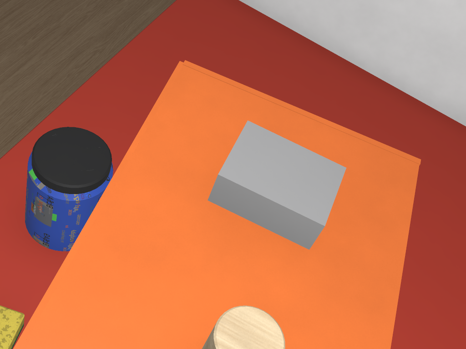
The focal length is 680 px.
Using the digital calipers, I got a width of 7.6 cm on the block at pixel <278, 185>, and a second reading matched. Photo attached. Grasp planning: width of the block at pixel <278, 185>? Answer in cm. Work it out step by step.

Real size = 7.6 cm (as stated)
There's nothing to calculate: the width is 7.6 cm.
